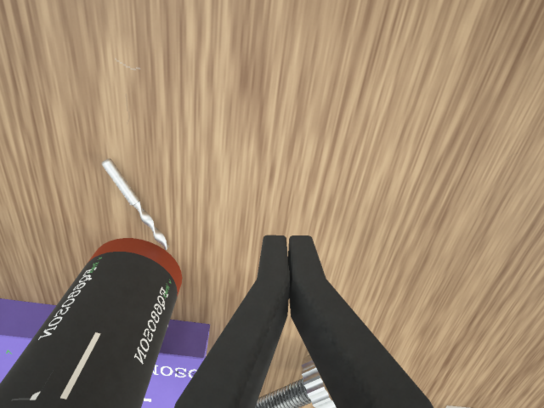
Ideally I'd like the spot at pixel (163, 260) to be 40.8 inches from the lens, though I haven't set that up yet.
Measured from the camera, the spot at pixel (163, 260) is 9.1 inches away.
